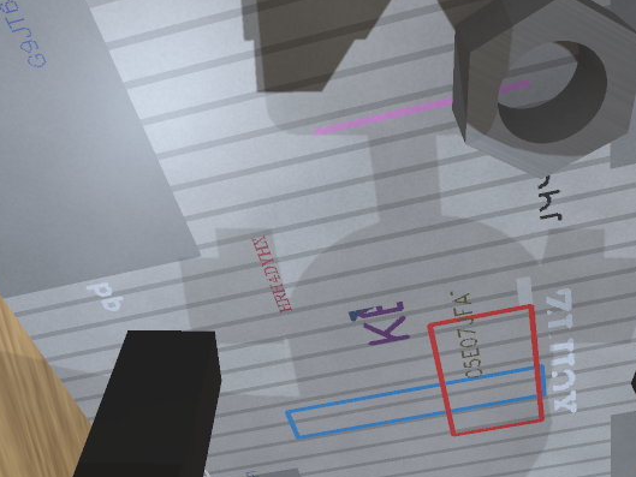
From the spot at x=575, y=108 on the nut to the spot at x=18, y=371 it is 6.5 in.
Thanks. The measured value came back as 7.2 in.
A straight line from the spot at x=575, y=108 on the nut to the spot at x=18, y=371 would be 7.2 in long.
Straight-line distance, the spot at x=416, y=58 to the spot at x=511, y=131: 1.1 in.
